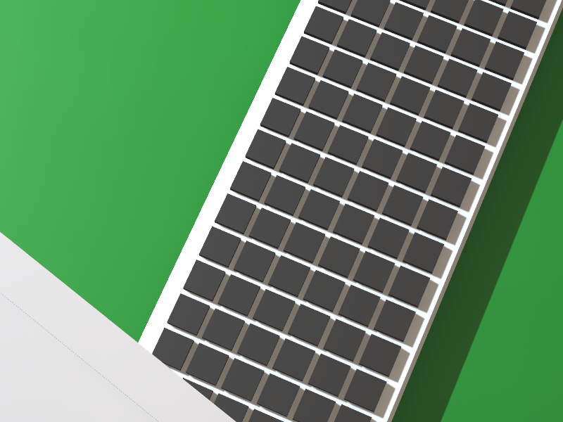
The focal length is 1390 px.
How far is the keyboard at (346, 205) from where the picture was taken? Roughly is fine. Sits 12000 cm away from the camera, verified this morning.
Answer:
I think there's been a mix-up: it looks like 70 cm, not 12000 cm.
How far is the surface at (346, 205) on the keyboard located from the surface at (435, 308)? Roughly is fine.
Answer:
about 7 cm
